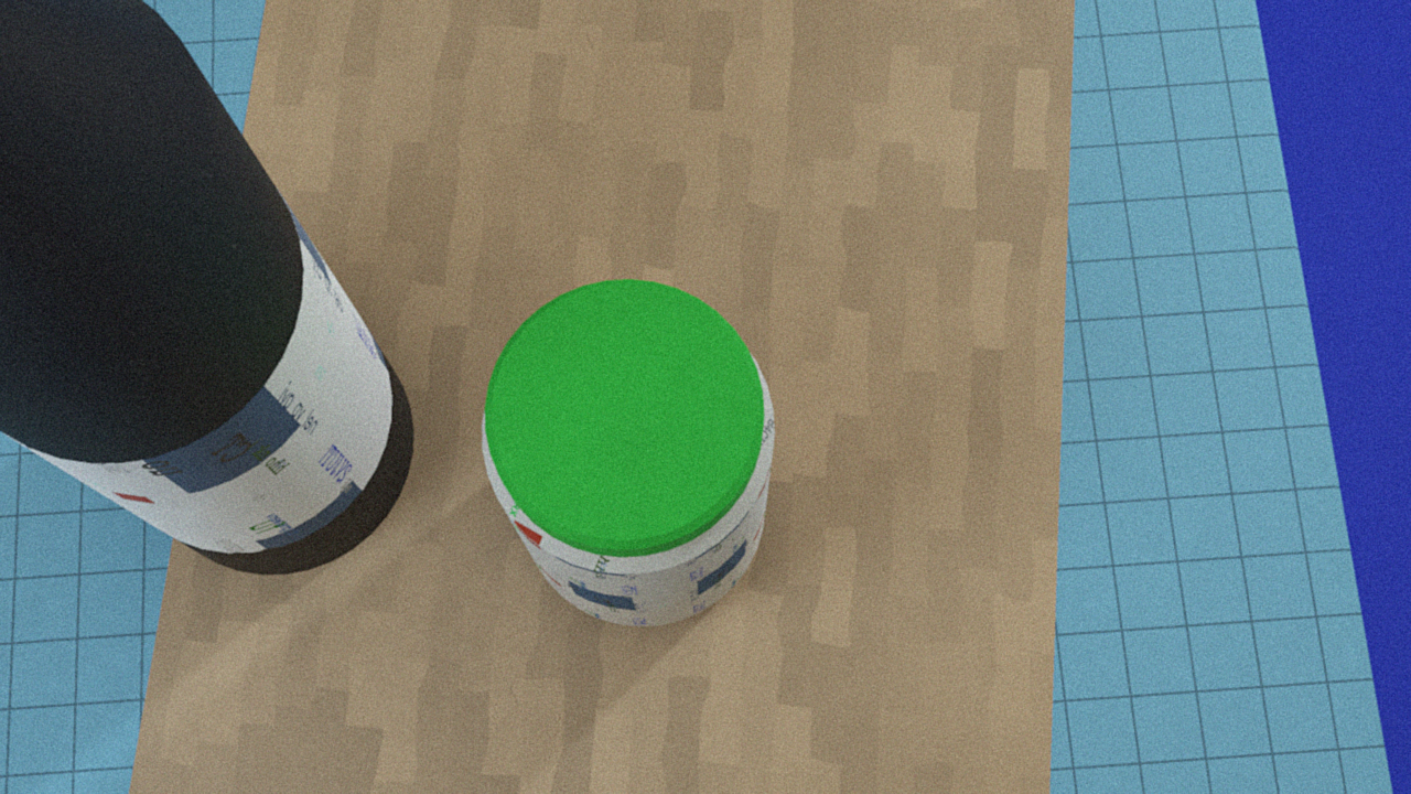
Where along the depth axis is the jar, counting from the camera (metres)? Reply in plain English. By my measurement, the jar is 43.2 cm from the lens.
That's 0.432 metres.
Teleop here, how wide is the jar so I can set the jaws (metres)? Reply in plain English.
0.076 metres wide.
